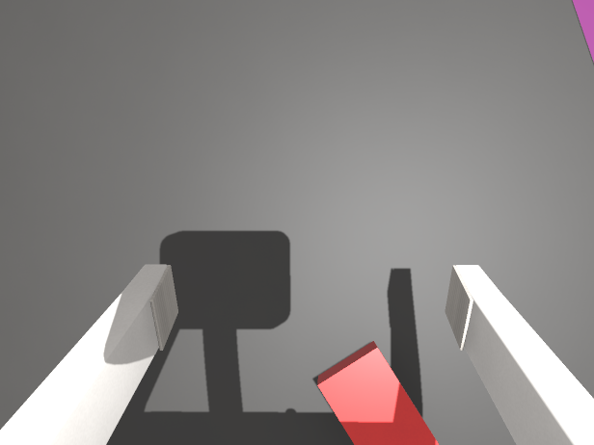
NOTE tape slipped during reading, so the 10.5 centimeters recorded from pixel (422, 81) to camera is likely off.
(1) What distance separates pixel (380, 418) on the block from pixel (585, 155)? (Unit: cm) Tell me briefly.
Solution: It comes to 17.2 cm.
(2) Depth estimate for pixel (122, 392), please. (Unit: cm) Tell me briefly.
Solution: It's 13.4 cm away.
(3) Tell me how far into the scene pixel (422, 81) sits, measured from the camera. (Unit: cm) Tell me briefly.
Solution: Roughly 24.9 cm.
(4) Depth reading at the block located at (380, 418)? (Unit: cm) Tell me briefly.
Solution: Its depth is about 22 cm.
